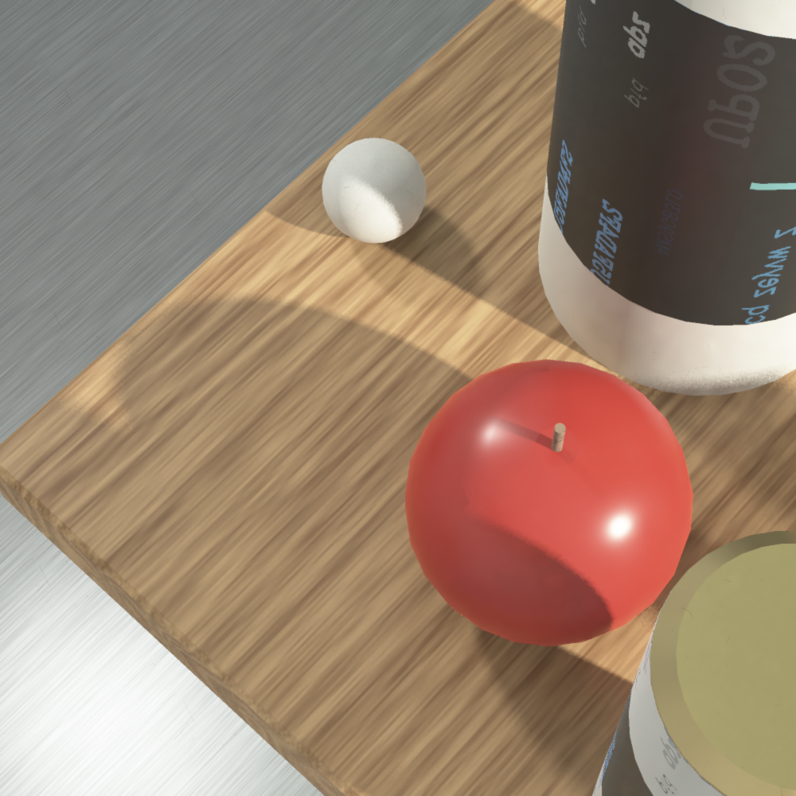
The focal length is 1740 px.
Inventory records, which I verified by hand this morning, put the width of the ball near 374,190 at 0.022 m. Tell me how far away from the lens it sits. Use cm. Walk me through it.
Real size = 2.2 cm, as given
Edge pixels: (327, 213), (420, 167)
Apparent size = sqrt((420 - 327)^2 + (213 - 167)^2) = 104 px
Distance = focal length * real size / apparent size = 1740 * 2.2 / 104 = 36.8 cm
